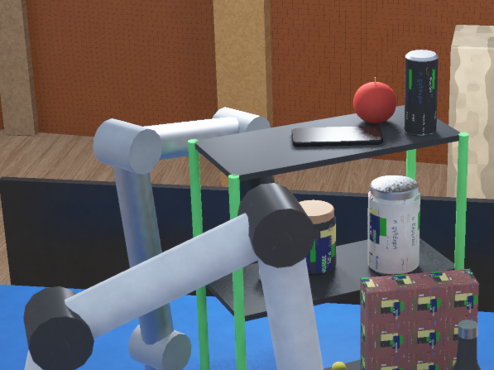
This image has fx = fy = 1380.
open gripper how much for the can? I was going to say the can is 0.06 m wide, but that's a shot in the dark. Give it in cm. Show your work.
Distance from the camera ≈ 224.6 cm
Edge pixels: (404, 92), (437, 93)
Span in pixels = √((437 − 404)² + (93 − 92)²) = 33 px
True span = distance from the camera × span in pixels / focal length = 224.6 × 33 / 1380 = 5.4 cm
